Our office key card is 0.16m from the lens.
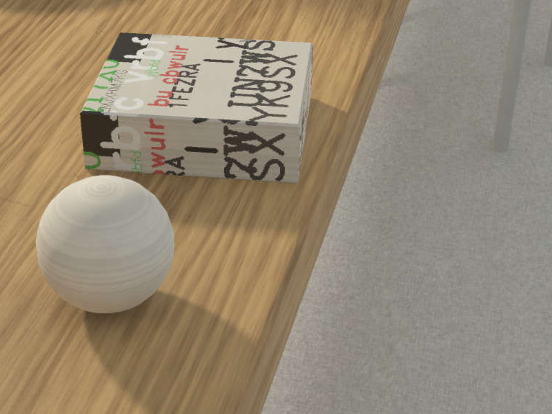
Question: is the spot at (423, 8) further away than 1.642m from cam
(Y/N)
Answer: Y.

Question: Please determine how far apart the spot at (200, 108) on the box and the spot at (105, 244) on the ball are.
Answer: 0.1m.

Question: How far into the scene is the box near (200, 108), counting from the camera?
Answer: 0.411m.

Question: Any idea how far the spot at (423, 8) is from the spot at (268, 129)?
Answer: 2.238m.

